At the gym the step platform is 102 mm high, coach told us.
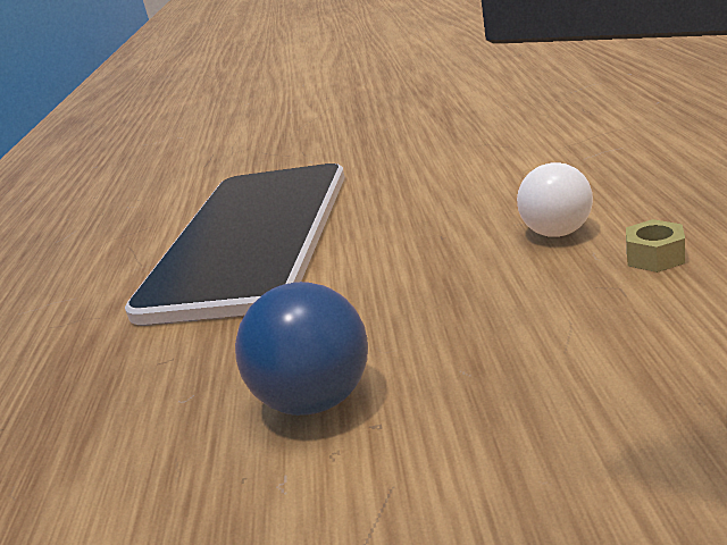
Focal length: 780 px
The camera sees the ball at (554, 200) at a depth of 294 mm.
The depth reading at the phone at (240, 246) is 341 mm.
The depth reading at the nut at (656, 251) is 269 mm.
